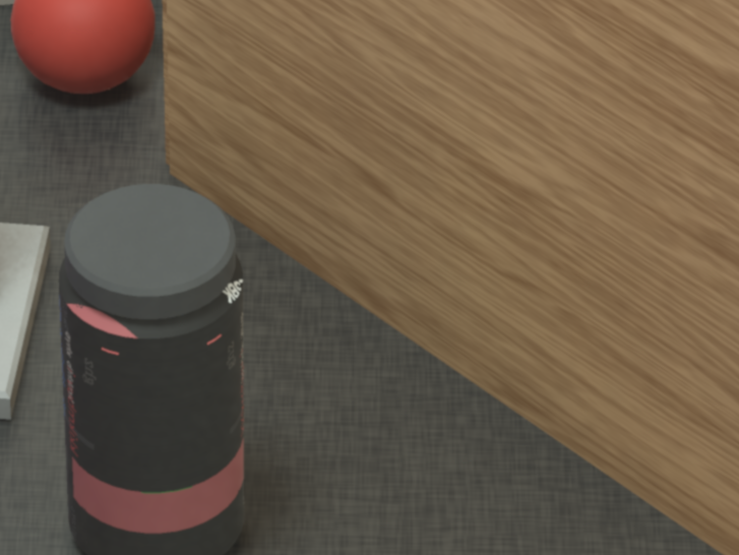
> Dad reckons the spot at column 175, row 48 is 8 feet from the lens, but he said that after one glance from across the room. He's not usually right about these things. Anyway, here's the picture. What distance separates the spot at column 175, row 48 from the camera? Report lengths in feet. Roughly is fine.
6 feet, roughly.
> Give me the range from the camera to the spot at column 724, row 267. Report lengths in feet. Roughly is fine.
It's about 6 feet away.
